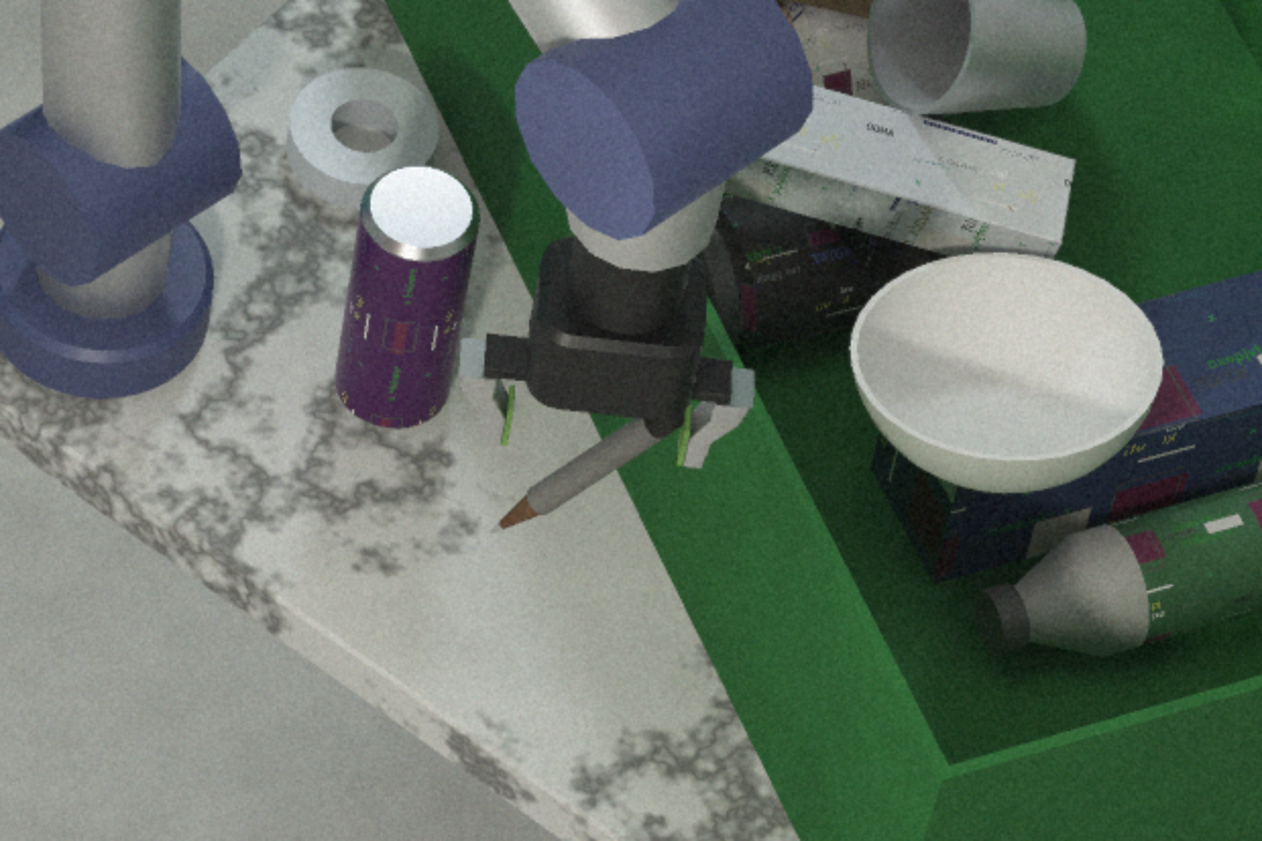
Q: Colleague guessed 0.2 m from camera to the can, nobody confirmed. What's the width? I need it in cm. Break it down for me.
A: Depth ≈ 273.7 cm
Edges: (349, 287), (463, 307)
Apparent span = sqrt((463 - 349)^2 + (307 - 287)^2) = 116 px
Focal length ≈ 6170 px
True span = depth * apparent span / focal length = 273.7 * 116 / 6170 = 5.1 cm
